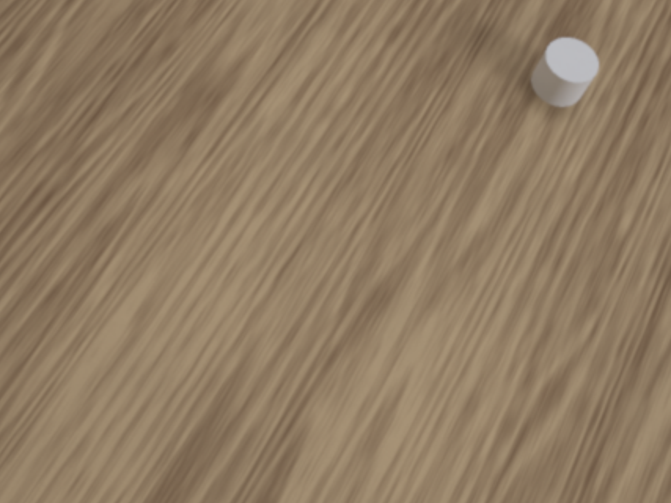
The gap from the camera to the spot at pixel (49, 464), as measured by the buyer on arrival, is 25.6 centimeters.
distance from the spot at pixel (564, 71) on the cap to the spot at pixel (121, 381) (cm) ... 16.8
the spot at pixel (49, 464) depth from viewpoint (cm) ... 25.6
